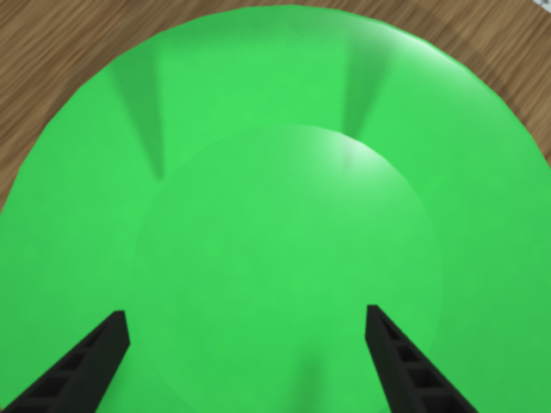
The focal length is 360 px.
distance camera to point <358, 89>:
187 millimeters
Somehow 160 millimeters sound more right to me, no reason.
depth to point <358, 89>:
187 millimeters
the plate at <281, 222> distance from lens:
182 millimeters
